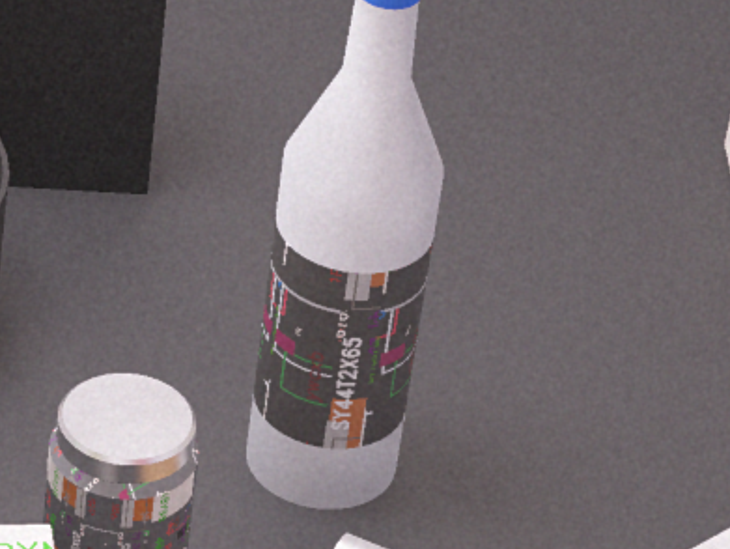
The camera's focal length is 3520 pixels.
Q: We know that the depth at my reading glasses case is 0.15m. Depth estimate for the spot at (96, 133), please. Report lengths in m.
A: 1.9
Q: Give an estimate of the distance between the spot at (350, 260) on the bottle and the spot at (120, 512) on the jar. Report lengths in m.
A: 0.17
